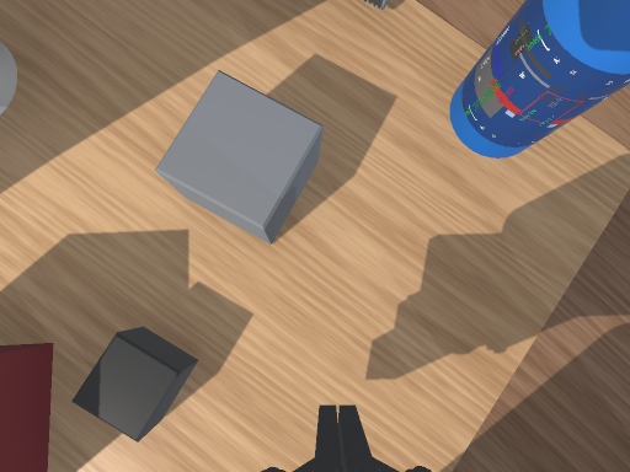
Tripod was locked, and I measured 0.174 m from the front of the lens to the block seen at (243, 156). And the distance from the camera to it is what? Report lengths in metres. 0.174 meters
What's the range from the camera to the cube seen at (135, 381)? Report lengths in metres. 0.177 meters
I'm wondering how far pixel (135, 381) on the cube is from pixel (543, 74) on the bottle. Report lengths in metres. 0.216 meters
